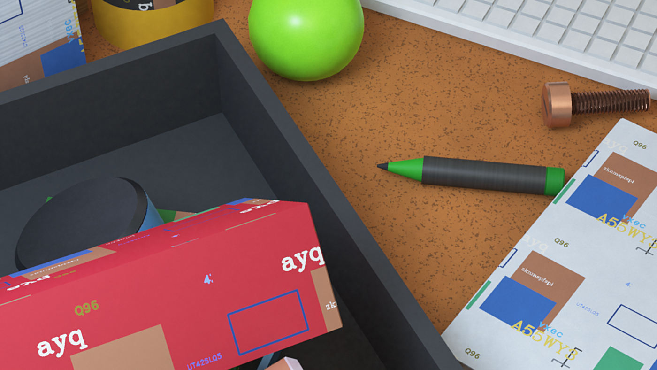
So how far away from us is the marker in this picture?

roughly 901 mm

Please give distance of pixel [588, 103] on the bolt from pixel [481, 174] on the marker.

roughly 97 mm

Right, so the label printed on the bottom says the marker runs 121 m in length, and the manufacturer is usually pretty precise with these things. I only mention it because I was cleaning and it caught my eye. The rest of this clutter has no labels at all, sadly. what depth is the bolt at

roughly 939 mm

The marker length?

Roughly 121 mm. The 121 m figure must have the wrong number or unit.

